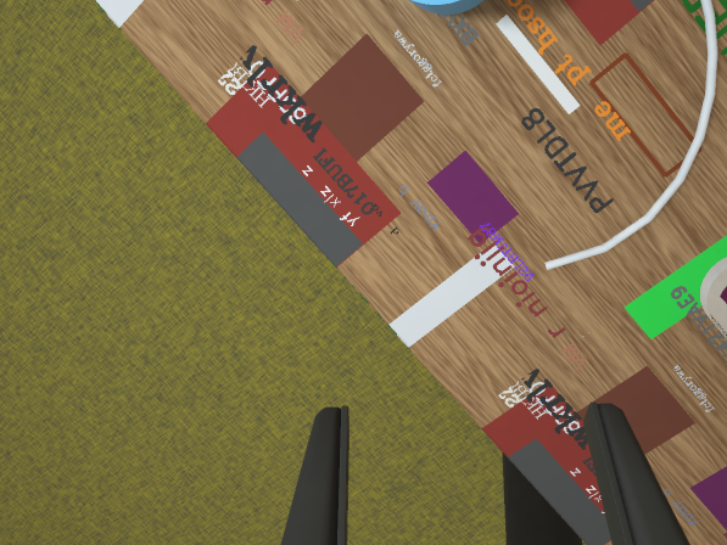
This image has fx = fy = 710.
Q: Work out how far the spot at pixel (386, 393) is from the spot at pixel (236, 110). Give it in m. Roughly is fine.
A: 0.87 m
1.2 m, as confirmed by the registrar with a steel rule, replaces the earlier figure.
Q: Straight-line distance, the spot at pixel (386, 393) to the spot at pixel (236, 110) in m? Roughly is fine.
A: 1.2 m
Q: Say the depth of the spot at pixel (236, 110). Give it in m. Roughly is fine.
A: 0.65 m
